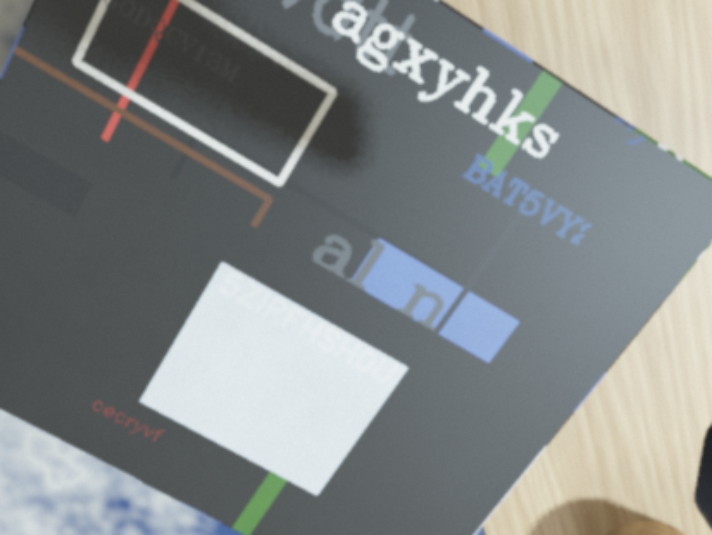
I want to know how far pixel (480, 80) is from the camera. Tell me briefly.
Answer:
The depth of pixel (480, 80) is 19.7 cm.
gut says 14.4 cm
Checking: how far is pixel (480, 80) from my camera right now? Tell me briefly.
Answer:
Pixel (480, 80) has a depth from the camera of 19.7 cm.
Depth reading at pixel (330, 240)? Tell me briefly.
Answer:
The depth of pixel (330, 240) is 20.8 cm.
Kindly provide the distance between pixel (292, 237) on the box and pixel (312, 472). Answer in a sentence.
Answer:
From pixel (292, 237) on the box to pixel (312, 472) it is 6.6 cm.
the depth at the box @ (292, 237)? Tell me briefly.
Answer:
The camera is separated from the box @ (292, 237) by 20.8 cm.
